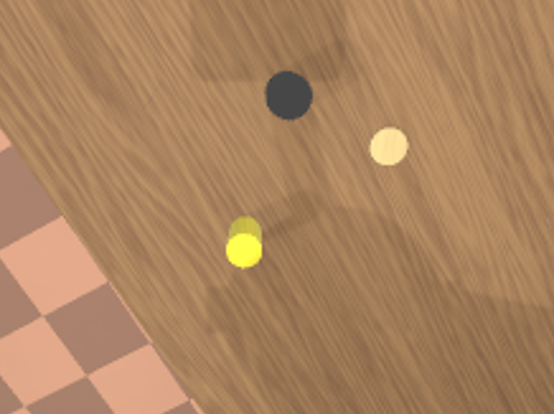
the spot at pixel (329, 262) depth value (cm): 28.4
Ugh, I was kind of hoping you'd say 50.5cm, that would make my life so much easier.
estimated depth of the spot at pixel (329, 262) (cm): 28.4
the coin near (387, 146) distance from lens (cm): 26.7
